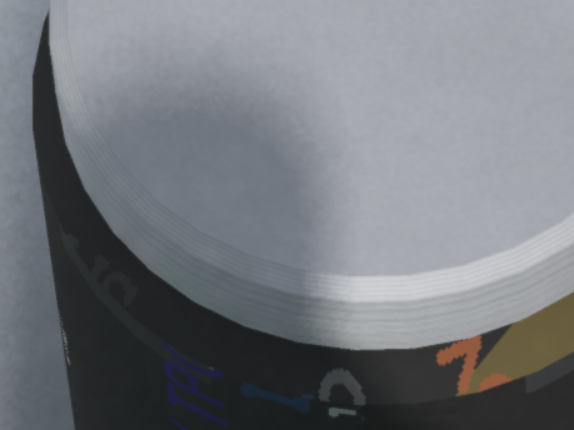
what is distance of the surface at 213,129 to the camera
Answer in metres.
The range from the camera to the surface at 213,129 is 0.757 meters.
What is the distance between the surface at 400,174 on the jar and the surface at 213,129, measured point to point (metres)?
Taking depth into account, the surface at 400,174 on the jar and the surface at 213,129 are 0.021 meters apart.
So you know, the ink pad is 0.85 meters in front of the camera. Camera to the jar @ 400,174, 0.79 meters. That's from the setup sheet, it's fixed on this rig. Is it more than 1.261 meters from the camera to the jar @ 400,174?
no
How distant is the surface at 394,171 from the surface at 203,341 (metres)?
The vector from the surface at 203,341 to the surface at 394,171 has a length of 0.031 meters.
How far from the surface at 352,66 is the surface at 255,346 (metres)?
Going straight from the surface at 255,346 to the surface at 352,66 covers 0.033 meters.
